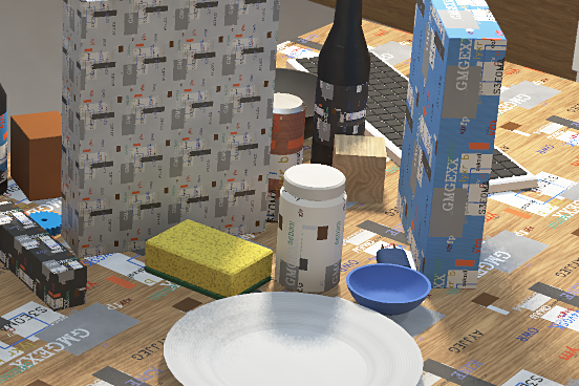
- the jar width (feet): 0.2
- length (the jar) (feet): 0.4
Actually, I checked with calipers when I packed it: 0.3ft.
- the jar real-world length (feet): 0.3
